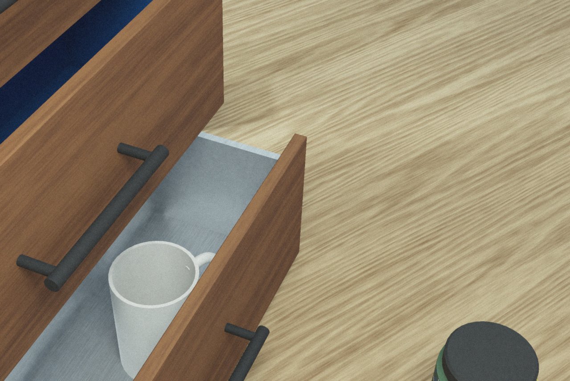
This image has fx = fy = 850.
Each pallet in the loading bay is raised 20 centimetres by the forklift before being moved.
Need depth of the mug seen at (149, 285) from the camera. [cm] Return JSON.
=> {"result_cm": 77.8}
